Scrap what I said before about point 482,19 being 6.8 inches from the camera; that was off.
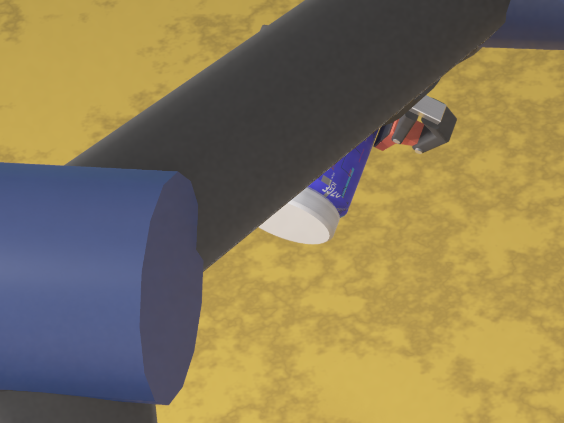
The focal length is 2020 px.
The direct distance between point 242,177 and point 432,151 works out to 73.6 inches.
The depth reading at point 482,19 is 37.5 inches.
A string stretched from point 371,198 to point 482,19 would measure 64.7 inches.
